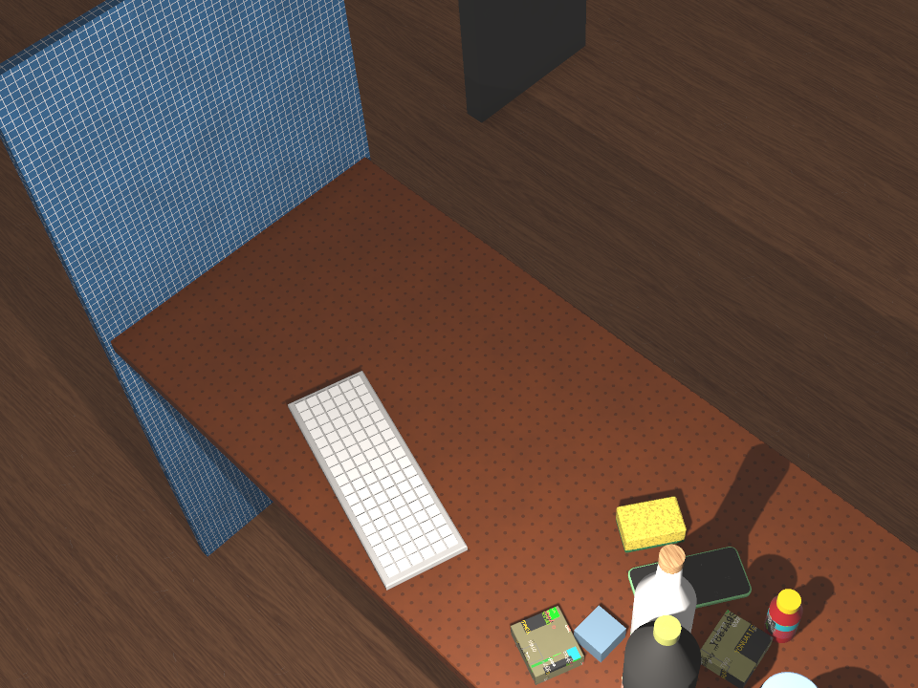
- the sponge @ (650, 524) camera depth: 1.8 metres
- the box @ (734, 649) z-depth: 1.69 metres
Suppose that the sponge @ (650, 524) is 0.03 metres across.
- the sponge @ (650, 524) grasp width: 0.03 metres
